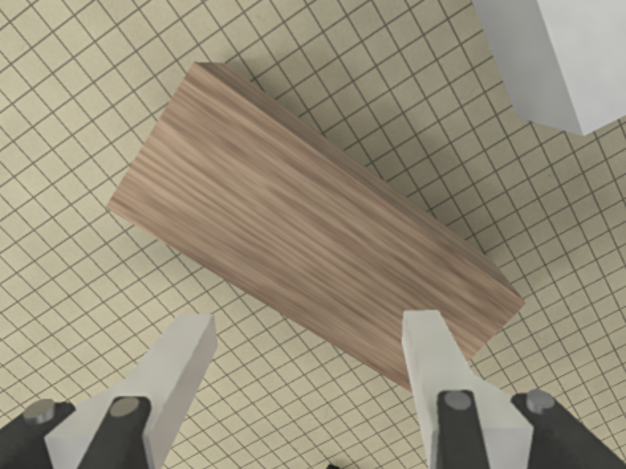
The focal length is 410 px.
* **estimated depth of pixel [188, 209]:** 0.11 m
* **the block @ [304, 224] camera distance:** 0.11 m
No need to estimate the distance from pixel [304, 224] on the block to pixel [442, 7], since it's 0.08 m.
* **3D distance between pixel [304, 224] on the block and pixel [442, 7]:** 0.08 m
